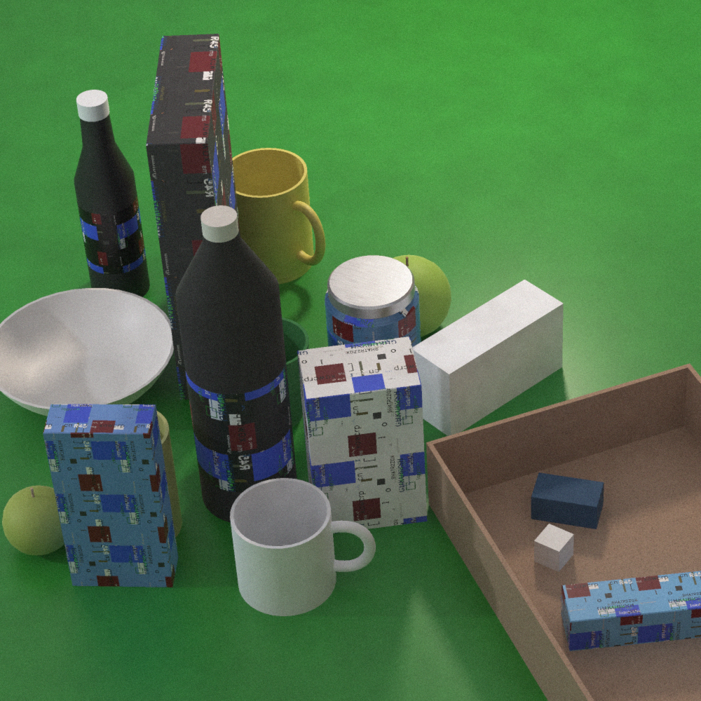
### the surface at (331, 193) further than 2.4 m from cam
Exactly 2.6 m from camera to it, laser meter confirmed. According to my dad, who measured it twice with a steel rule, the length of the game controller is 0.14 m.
yes

